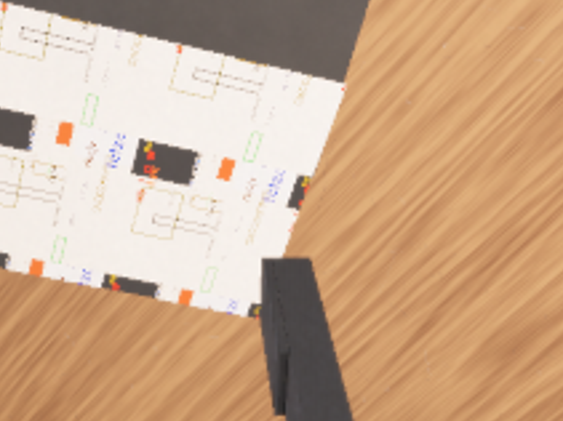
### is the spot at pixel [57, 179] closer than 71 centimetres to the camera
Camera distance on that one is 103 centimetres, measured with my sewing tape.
no

